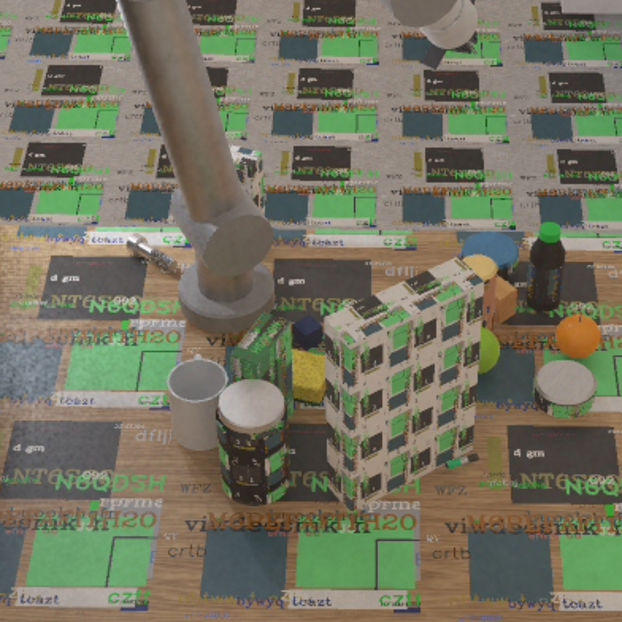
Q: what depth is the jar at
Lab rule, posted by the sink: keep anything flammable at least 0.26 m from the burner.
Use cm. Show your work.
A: Real size ≈ 16.6 cm
Opposite edges: (250, 379), (256, 504)
Size in pixels = √((256 - 250)² + (504 - 379)²) = 125 px
Focal length ≈ 1660 px
Distance from the camera = focal length · real size / size in pixels = 1660 · 16.6 / 125 = 220.4 cm
